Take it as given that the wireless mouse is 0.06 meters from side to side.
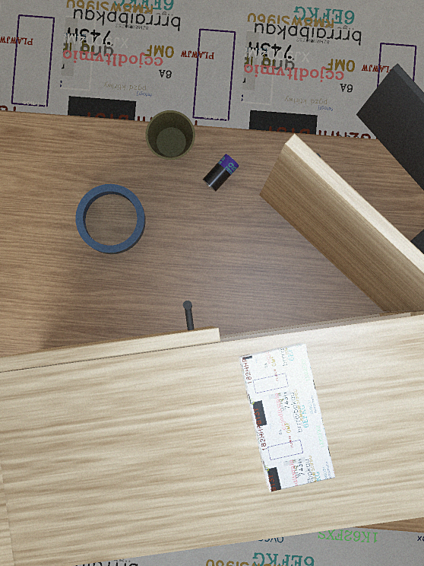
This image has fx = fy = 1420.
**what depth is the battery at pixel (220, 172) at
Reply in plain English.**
Along the camera's viewing axis, the battery at pixel (220, 172) is 2.02 meters out.

